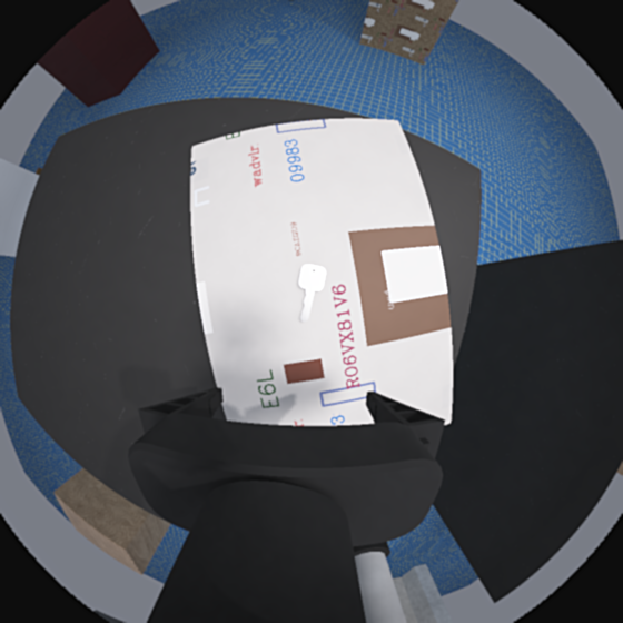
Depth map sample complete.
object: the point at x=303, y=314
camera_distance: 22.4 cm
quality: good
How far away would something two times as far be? 44.8 cm
